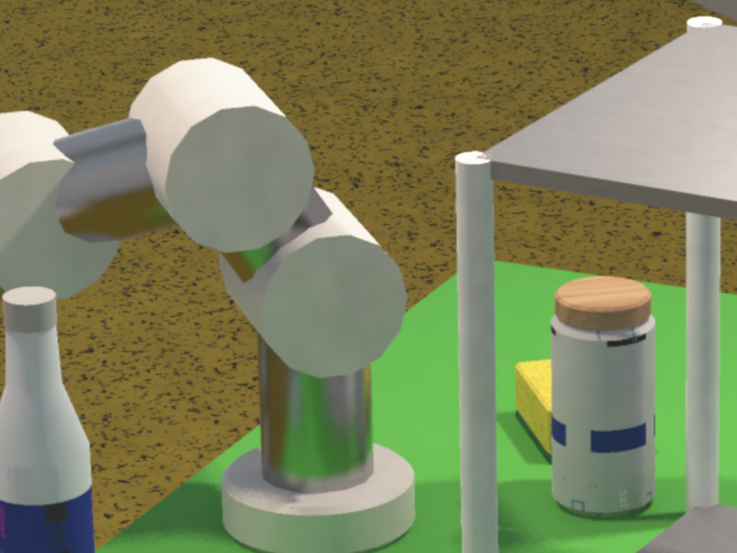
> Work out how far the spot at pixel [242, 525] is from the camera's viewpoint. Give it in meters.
2.74 metres.
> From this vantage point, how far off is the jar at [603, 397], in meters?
2.74 metres.
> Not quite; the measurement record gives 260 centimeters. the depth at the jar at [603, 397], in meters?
2.6 metres.
